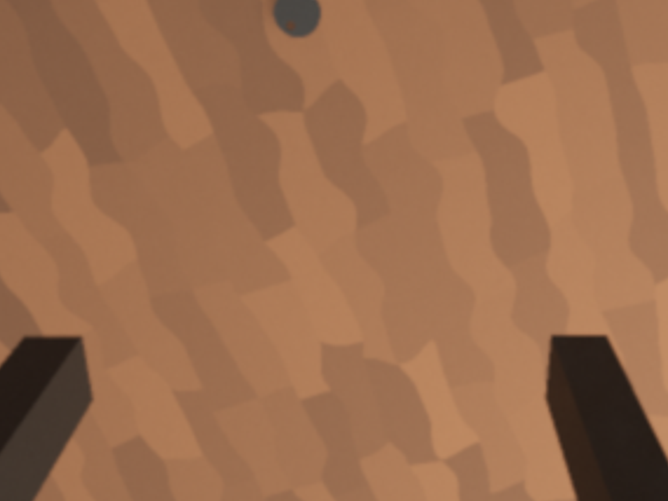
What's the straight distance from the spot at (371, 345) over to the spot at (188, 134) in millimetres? 142mm.
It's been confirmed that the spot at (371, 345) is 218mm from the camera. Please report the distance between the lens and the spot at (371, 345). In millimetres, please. 218mm.
